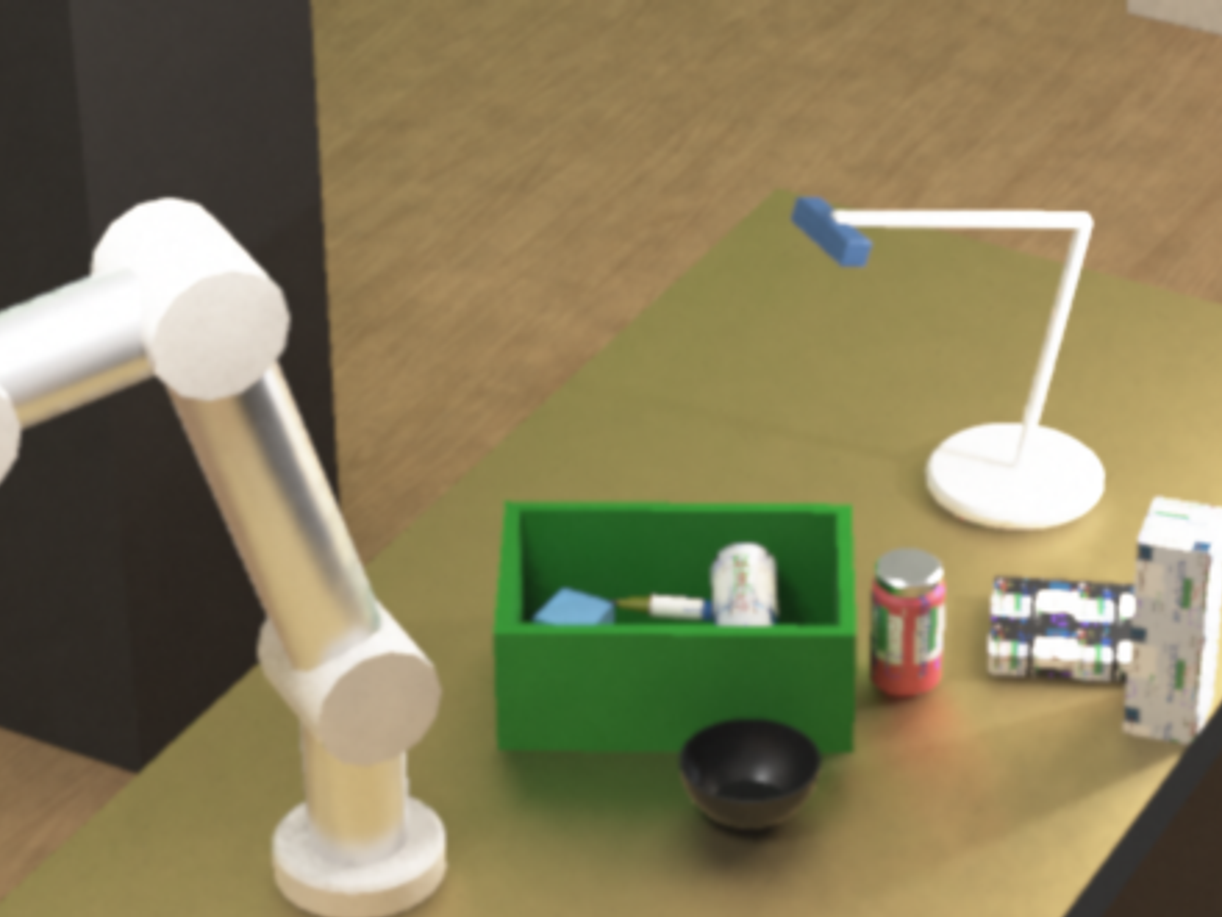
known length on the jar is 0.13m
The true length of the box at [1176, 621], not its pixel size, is 0.21m.
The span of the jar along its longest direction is 0.13m.
